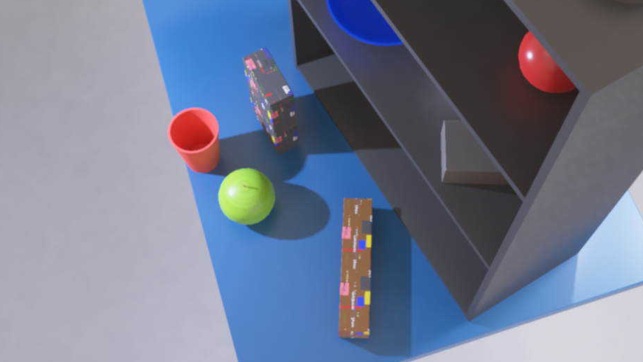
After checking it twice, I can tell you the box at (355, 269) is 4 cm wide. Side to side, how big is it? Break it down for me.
Actual span: about 4.0 cm (given)
No estimate is needed, so the answer is 4.0 cm.
